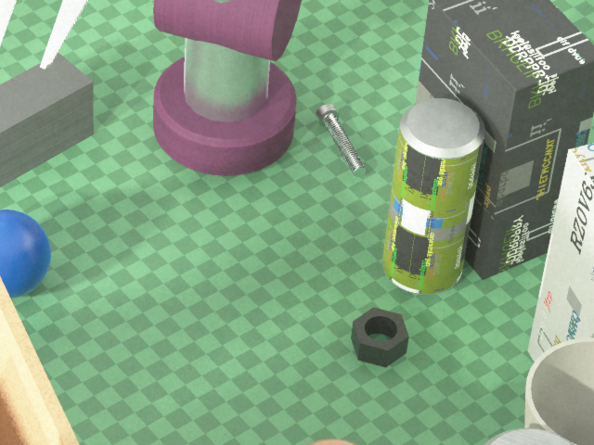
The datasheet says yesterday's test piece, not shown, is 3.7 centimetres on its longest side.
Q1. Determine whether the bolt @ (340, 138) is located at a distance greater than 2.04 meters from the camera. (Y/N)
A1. N

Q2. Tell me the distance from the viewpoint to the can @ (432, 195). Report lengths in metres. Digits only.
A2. 1.45

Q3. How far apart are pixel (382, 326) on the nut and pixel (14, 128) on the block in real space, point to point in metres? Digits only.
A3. 0.28

